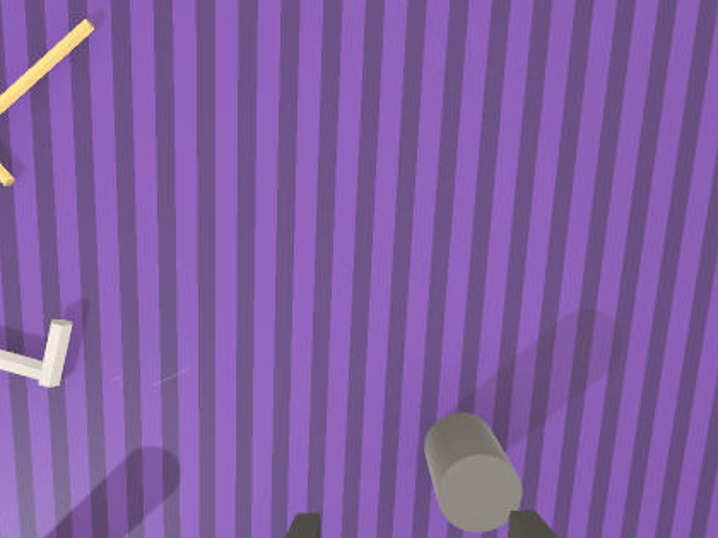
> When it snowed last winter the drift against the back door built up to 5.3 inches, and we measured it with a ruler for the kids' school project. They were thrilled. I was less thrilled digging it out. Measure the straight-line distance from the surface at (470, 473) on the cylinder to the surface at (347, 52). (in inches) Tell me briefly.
Around 6.2 inches.
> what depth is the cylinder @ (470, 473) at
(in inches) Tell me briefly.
It's 6.7 inches away.
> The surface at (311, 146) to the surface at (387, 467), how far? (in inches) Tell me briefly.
The distance is about 5.3 inches.
